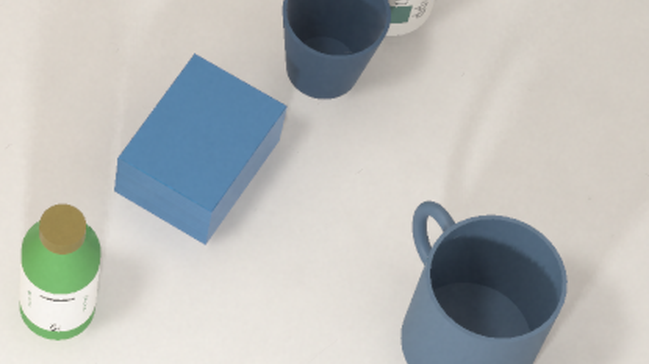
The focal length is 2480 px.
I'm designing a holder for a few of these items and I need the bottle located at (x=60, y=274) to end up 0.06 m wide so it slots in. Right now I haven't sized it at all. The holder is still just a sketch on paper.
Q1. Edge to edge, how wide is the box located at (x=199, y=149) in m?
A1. Edge to edge, the box located at (x=199, y=149) spans 0.08 m.

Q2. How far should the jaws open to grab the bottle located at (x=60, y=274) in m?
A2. The bottle located at (x=60, y=274) has a width of 0.05 m.

